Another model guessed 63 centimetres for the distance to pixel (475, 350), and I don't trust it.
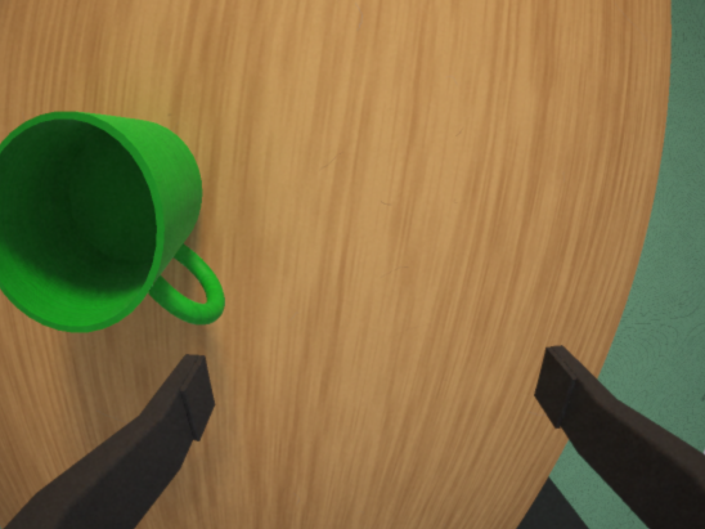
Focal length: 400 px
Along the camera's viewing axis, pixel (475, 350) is 30.2 centimetres out.
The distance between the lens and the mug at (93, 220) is 20.8 centimetres.
